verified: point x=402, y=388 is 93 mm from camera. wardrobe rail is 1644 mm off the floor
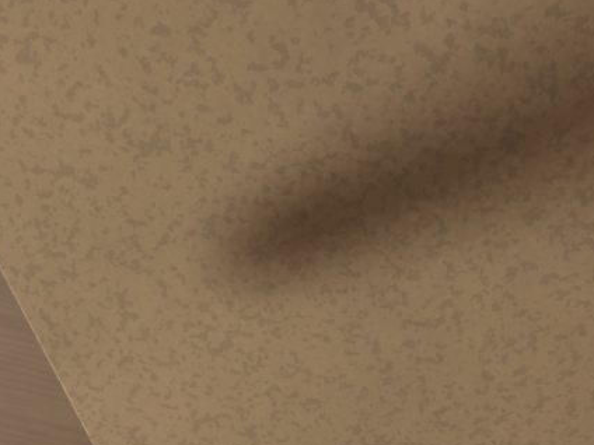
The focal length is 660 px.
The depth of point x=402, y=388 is 93 mm.
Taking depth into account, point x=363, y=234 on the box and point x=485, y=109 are 21 mm apart.
